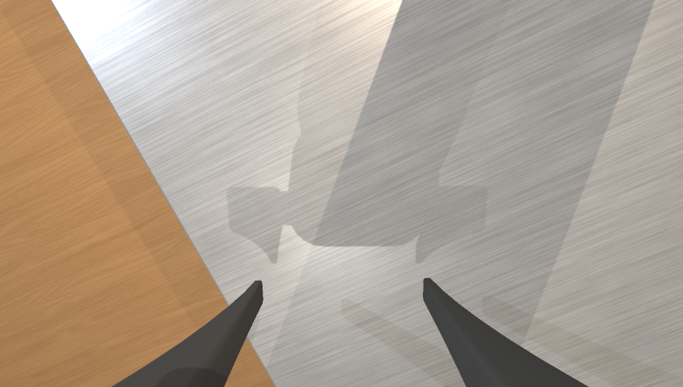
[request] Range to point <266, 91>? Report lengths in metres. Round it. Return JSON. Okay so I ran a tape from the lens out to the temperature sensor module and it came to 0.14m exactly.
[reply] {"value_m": 0.15}
